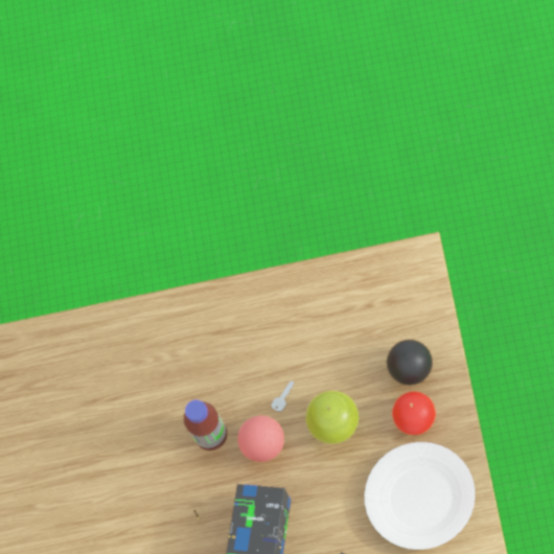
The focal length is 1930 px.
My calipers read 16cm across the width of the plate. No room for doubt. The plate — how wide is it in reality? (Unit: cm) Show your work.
True span ≈ 16.0 cm (your figure)
So the width is 16.0 cm.
